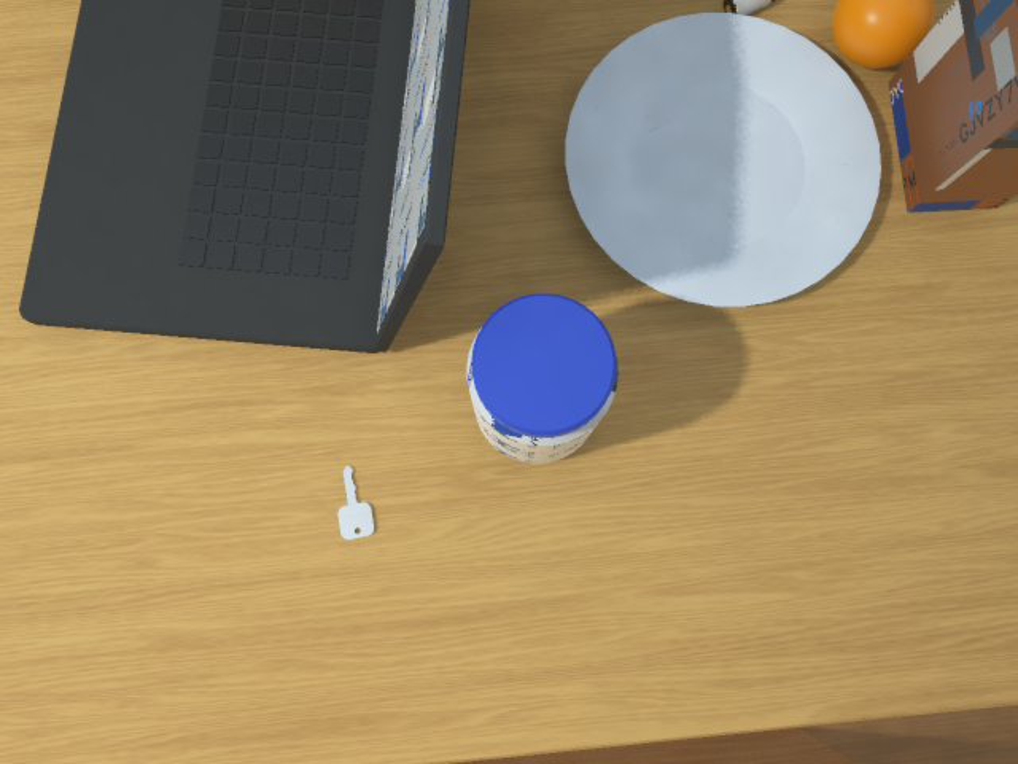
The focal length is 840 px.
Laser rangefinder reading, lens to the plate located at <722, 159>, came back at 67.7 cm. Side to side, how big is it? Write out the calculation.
Depth ≈ 67.7 cm (given)
Opposite edges: (567, 159), (880, 159)
Span in pixels = 880 - 567 = 313 px
True span = depth * span in pixels / focal length = 67.7 * 313 / 840 = 25.2 cm
